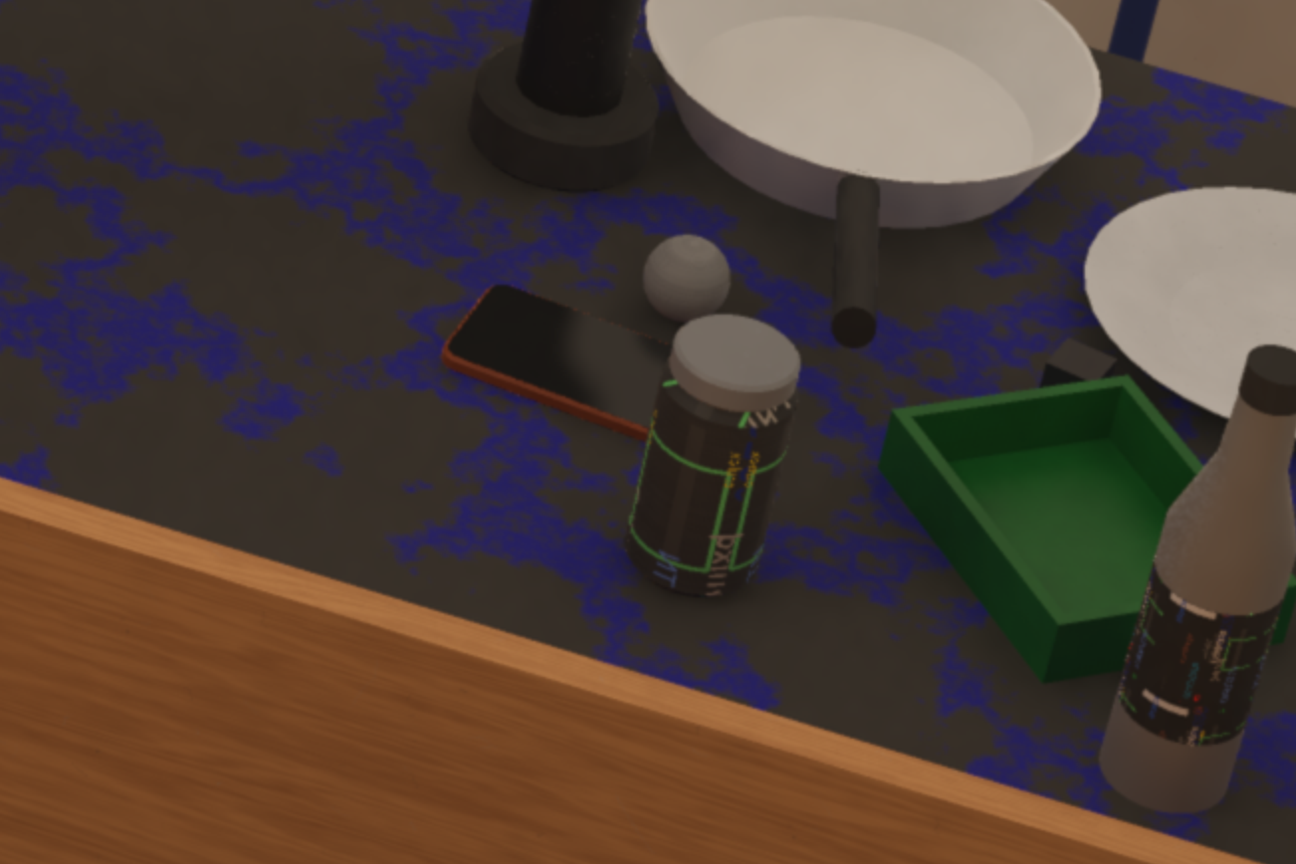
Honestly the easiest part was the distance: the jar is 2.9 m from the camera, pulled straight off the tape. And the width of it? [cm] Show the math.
Distance from the camera ~ 290.0 cm (given)
Edge pixels: (647, 440), (781, 471)
Apparent span = sqrt((781 - 647)**2 + (471 - 440)**2) = 138 px
Focal length ~ 6350 px
Physical span = distance from the camera * apparent span / focal length = 290.0 * 138 / 6350 = 6.3 cm
